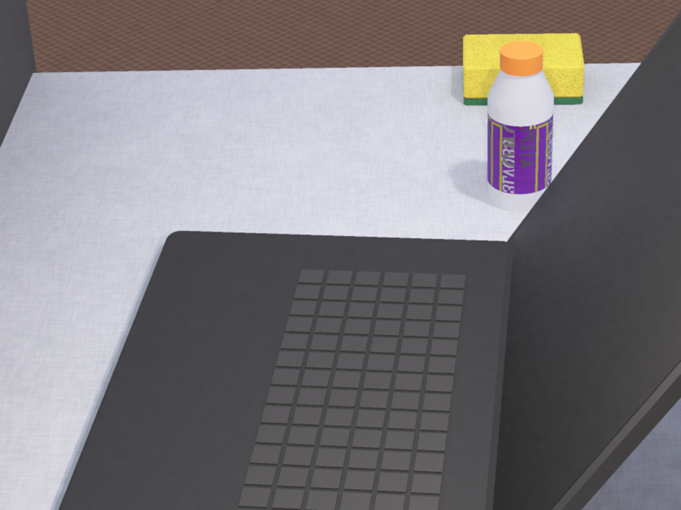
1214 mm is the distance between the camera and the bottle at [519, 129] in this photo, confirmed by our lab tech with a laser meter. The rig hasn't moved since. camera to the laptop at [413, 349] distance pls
1090 mm
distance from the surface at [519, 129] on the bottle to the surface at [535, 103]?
22 mm
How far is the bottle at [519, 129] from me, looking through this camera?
1214 mm
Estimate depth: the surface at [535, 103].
1207 mm
